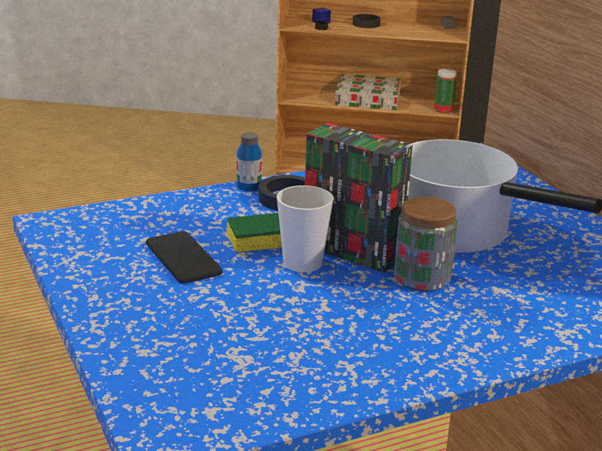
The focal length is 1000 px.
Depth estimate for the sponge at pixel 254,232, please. 156 cm, roughly.
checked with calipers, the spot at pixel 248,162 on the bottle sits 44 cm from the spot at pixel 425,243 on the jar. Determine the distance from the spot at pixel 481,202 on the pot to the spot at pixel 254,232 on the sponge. 36 cm
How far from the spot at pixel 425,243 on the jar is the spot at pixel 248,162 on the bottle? 44 cm, as you mentioned.
